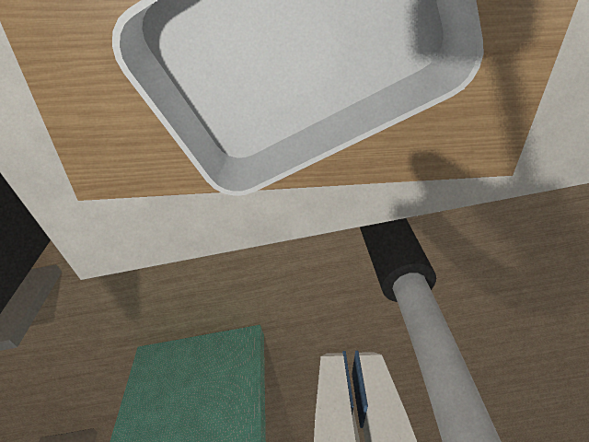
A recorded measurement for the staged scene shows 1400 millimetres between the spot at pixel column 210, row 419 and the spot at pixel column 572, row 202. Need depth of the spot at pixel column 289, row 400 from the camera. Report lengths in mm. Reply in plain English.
That's 1877 millimetres.

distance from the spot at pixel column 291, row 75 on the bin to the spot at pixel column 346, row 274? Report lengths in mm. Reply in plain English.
I get 1109 millimetres.

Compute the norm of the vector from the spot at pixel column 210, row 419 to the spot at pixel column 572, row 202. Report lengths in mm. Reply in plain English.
The answer is 1400 millimetres.

